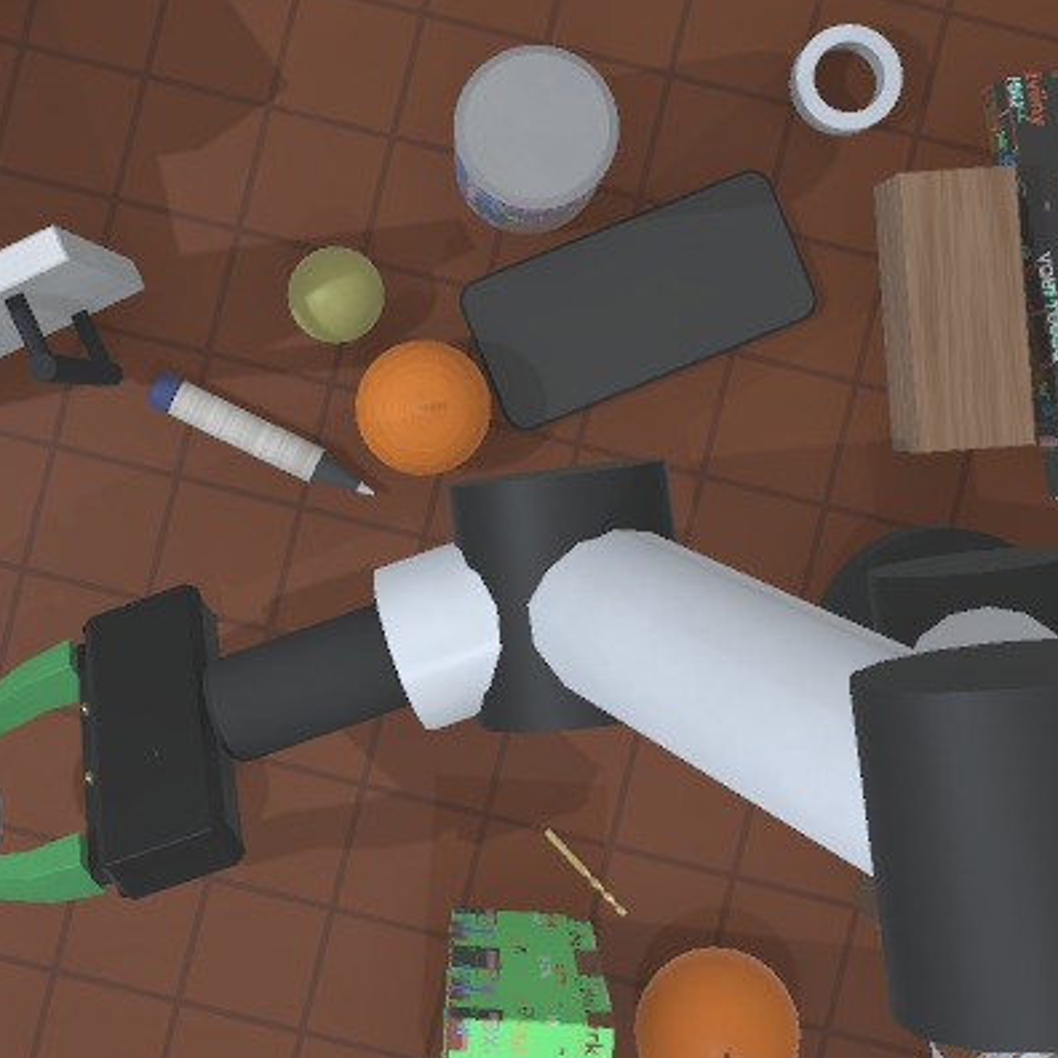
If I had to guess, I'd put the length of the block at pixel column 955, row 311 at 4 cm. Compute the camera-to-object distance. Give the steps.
Real span: about 11.8 cm
Edges: (944, 172), (964, 446)
Apparent span = sqrt((964 - 944)^2 + (446 - 172)^2) = 275 px
Focal length: about 2040 px
Distance from the camera = focal length * real span / apparent span = 2040 * 11.8 / 275 = 87.5 cm
